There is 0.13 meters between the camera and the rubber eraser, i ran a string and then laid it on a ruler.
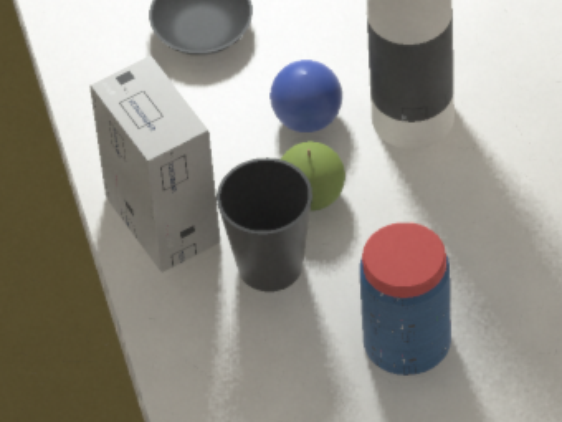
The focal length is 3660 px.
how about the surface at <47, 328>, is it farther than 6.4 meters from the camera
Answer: no
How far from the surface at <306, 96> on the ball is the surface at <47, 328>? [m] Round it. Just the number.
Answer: 0.8
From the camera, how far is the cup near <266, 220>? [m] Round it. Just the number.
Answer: 3.3
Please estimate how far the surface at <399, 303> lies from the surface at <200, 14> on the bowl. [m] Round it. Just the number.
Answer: 0.5
